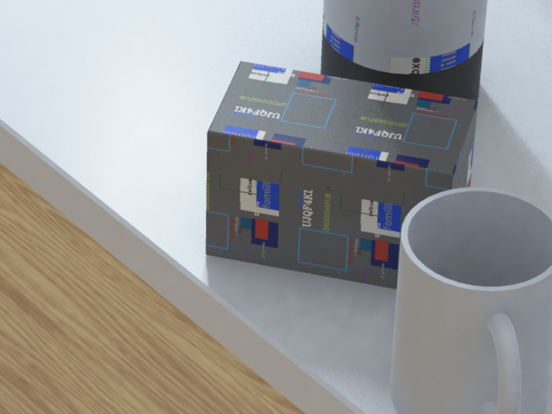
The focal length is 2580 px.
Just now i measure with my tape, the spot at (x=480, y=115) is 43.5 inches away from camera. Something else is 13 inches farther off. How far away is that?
56.5 inches
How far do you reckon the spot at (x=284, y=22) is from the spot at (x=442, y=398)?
10.9 inches
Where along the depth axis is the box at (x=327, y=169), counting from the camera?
38.7 inches
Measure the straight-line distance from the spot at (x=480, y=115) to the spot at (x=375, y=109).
4.5 inches
